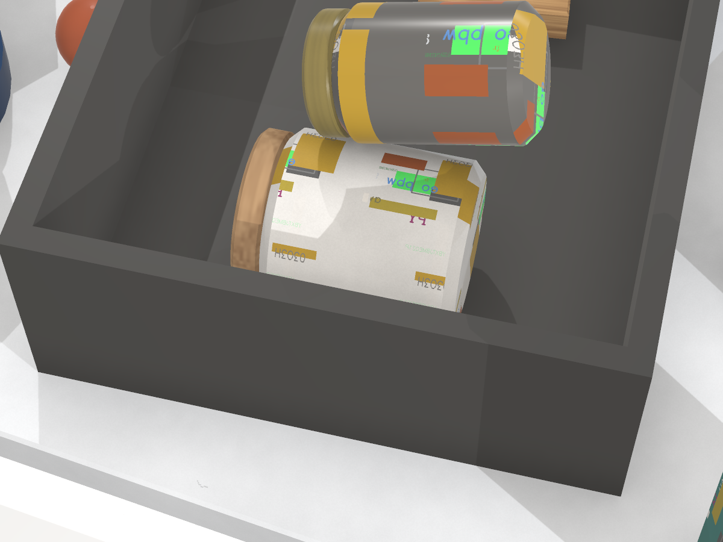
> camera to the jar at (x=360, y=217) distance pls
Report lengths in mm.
About 875mm
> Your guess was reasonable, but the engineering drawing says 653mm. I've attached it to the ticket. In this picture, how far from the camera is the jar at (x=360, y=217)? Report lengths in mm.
653mm
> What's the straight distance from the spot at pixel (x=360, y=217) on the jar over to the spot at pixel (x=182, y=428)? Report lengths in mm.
About 107mm
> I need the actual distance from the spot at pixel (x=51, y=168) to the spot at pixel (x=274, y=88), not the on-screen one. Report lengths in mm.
About 152mm
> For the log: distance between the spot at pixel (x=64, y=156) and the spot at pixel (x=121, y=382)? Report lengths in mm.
About 94mm
